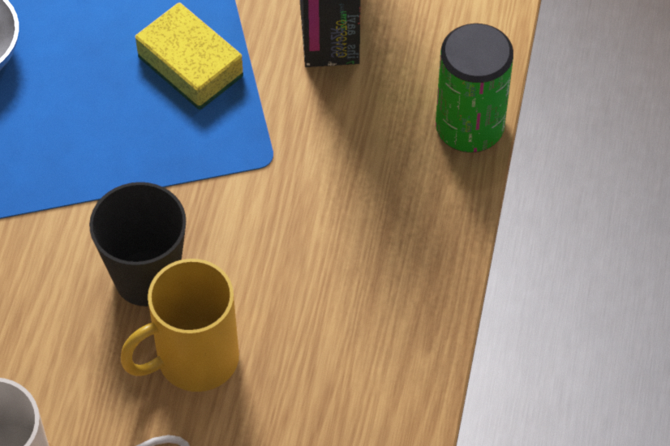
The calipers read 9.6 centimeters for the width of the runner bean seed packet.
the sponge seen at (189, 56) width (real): 7 centimeters
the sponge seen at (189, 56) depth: 195 centimeters
